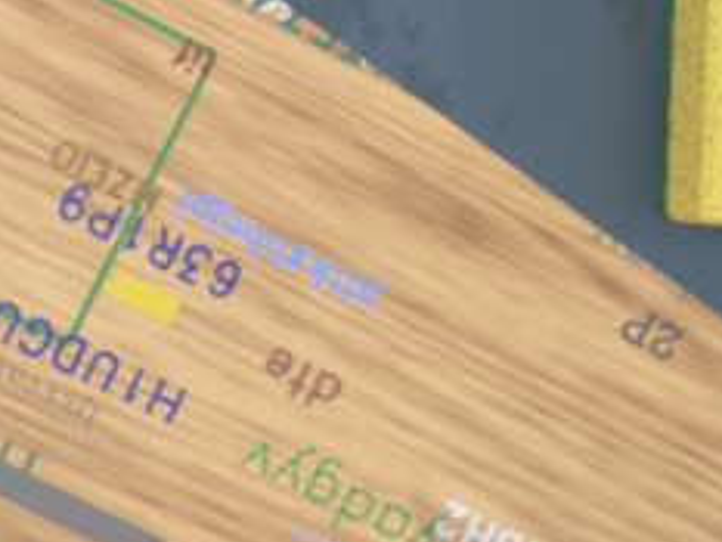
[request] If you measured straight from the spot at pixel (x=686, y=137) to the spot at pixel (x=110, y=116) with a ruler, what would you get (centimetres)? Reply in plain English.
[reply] 17.1 cm
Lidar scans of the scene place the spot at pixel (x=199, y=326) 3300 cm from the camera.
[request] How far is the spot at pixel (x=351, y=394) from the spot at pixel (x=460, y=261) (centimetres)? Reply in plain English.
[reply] That's roughly 5.4 cm.
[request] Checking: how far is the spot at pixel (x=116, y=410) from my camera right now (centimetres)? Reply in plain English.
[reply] That's 29.8 cm.
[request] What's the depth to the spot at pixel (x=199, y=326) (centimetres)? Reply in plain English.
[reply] Roughly 30 cm. The 3300 cm figure must have the wrong number or unit.
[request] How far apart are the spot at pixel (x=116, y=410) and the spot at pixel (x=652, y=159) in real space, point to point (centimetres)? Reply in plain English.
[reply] It comes to 18.5 cm.
